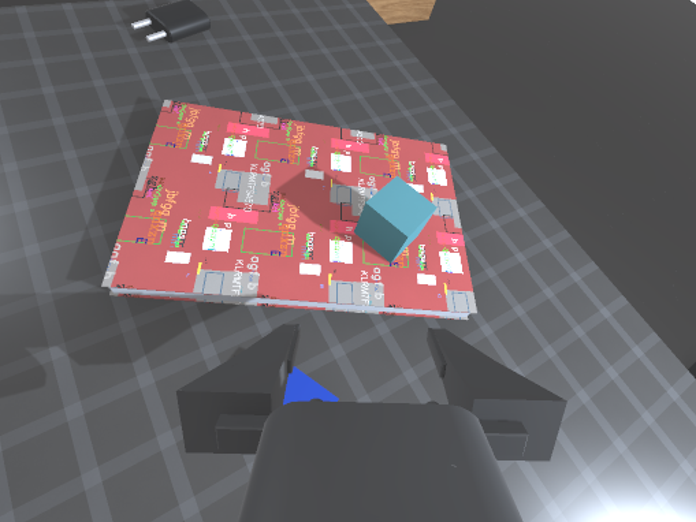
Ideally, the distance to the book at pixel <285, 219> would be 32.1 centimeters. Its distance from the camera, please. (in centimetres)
24.3 centimeters
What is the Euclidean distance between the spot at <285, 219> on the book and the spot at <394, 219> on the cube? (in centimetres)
7.2 centimeters
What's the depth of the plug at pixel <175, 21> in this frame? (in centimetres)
31.2 centimeters
